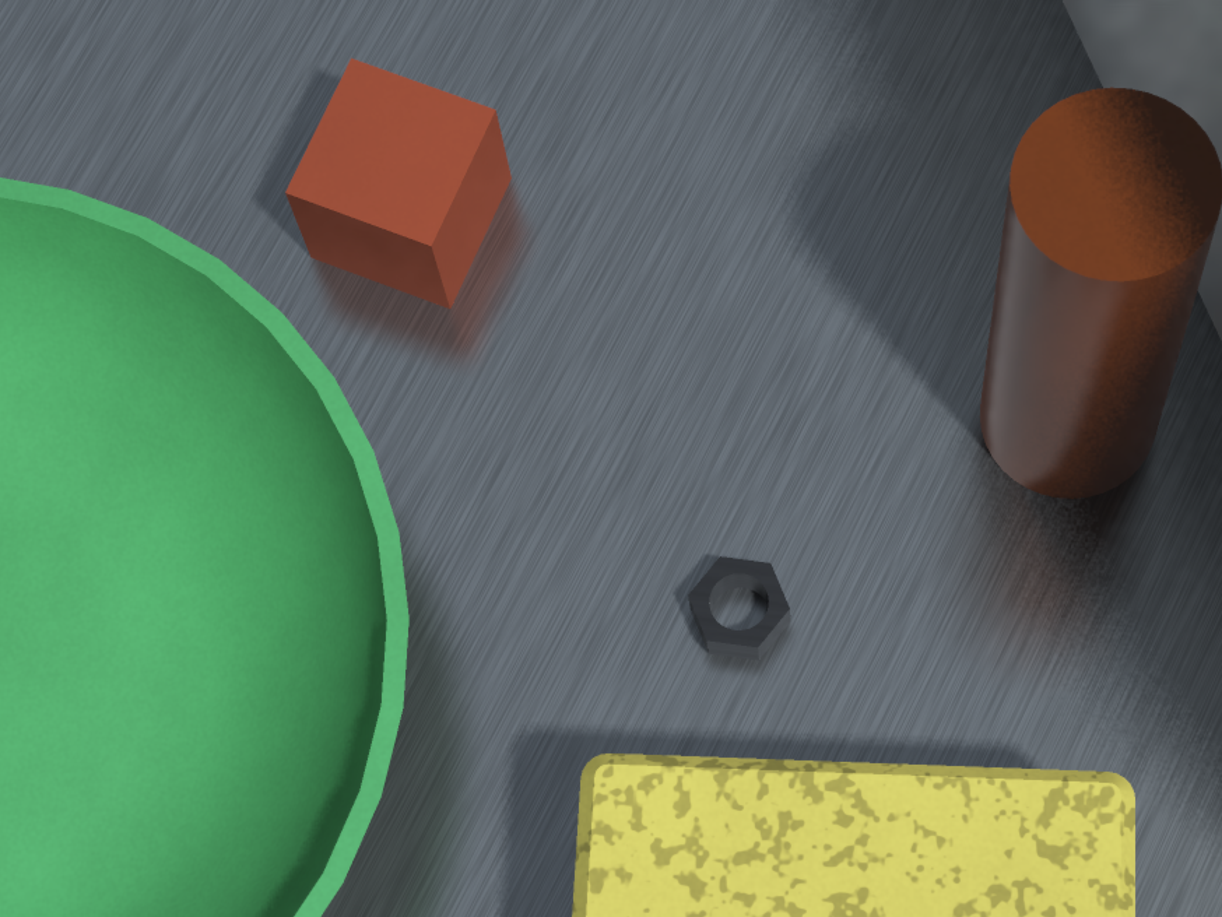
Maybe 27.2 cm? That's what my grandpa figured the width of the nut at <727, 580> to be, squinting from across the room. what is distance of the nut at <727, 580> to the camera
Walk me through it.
Real span ≈ 1.3 cm
Endpoints: (698, 625), (782, 590)
Span in the image = √((782 − 698)² + (625 − 590)²) = 91 px
Focal length ≈ 3050 px
Depth = focal length × real span ÷ span in the image = 3050 × 1.3 ÷ 91 = 43.6 cm
